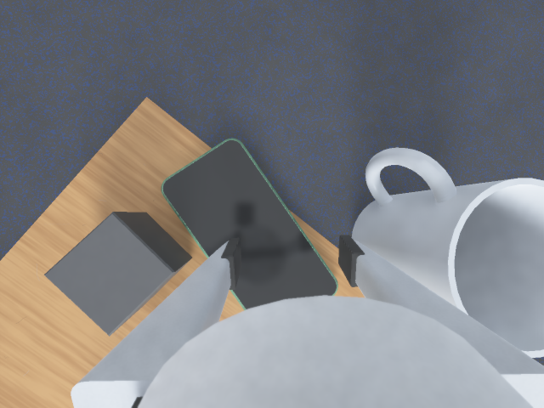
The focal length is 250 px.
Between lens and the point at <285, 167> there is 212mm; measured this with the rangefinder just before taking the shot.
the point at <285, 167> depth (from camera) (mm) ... 212
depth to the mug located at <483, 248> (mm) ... 180
